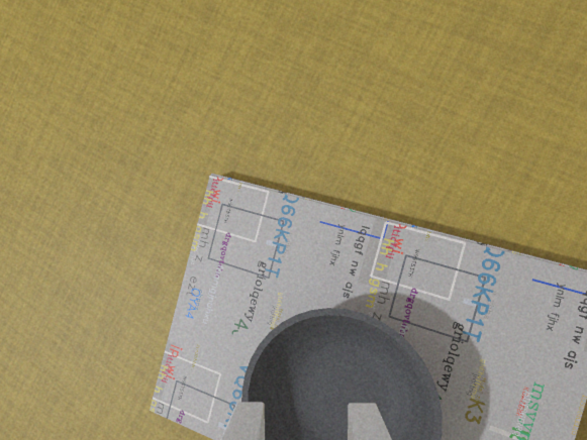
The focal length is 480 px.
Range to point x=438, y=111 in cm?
22.7

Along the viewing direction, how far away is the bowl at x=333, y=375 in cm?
22.1

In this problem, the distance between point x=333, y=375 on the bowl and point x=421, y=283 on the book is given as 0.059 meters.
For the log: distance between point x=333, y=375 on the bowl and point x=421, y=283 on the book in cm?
5.9

